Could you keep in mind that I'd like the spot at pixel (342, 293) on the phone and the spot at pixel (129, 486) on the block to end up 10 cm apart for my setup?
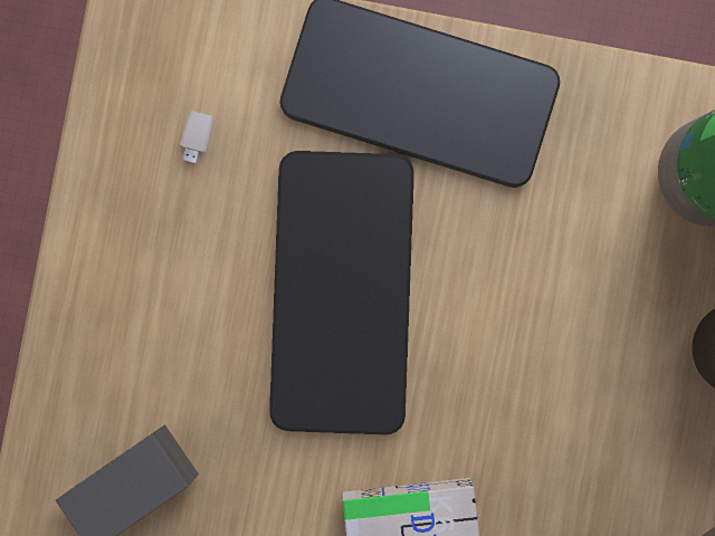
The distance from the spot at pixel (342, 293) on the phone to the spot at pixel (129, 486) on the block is 15 cm.
